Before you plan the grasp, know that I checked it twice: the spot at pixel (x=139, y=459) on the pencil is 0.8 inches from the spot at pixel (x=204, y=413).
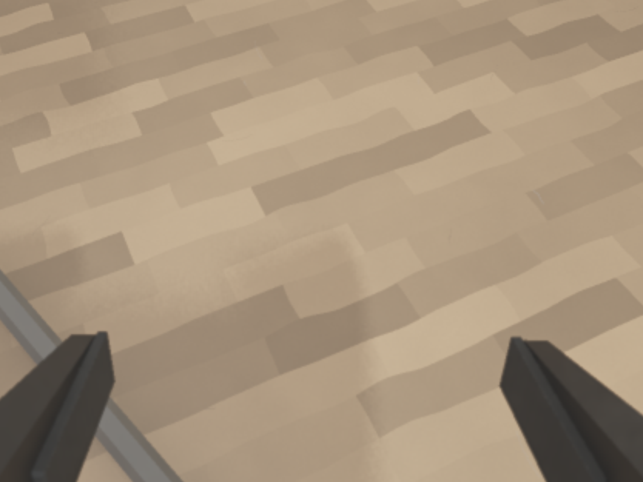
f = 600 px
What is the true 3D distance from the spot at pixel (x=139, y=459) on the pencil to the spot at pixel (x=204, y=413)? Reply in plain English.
Straight-line distance, the spot at pixel (x=139, y=459) on the pencil to the spot at pixel (x=204, y=413): 0.8 inches.
